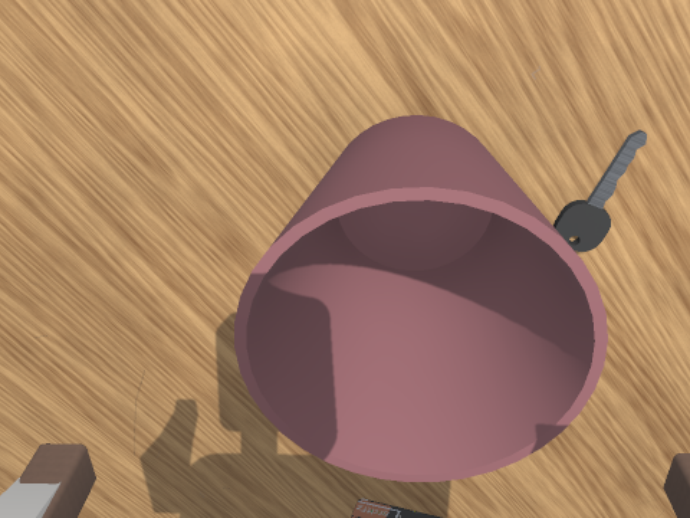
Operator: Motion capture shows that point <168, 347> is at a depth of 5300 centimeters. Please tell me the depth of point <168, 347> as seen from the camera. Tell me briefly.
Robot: Roughly 27.6 centimeters. The 5300 centimeters figure must have the wrong number or unit.
